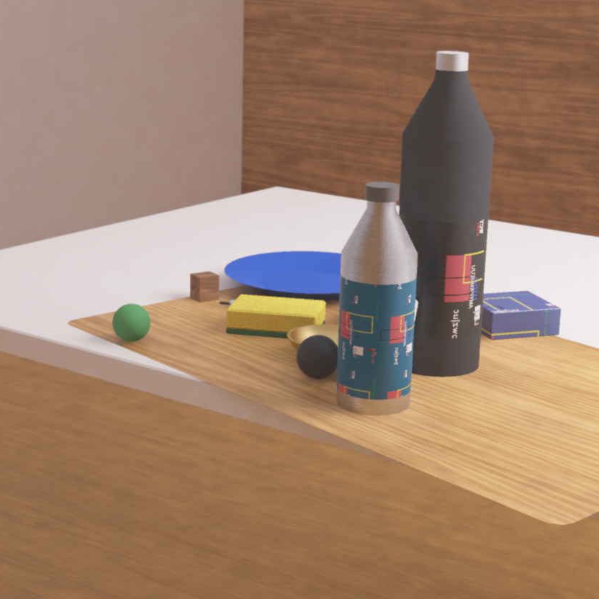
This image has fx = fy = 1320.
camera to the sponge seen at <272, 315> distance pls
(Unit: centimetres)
140

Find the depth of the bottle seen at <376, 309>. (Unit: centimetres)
115.9

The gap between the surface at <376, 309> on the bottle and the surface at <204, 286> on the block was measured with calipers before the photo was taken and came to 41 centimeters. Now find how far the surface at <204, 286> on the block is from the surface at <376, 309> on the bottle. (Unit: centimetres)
41

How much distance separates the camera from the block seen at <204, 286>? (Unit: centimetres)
152

